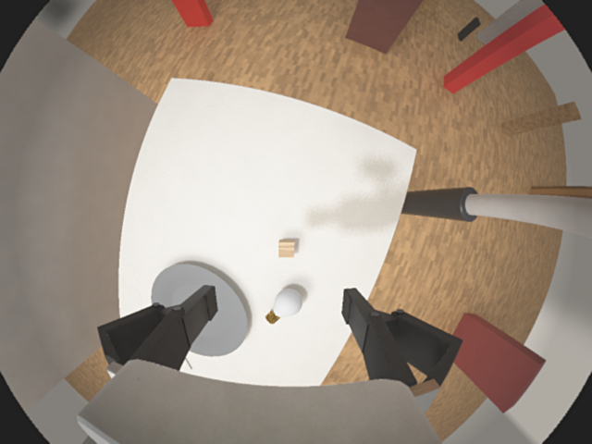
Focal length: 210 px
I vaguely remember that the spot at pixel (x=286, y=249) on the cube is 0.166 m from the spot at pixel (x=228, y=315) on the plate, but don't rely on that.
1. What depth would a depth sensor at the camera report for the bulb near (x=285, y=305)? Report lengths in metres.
0.357
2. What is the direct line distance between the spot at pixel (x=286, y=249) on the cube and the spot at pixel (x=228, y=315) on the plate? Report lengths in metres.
0.209
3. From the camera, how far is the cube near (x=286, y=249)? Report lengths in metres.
0.373
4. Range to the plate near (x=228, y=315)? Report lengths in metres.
0.407
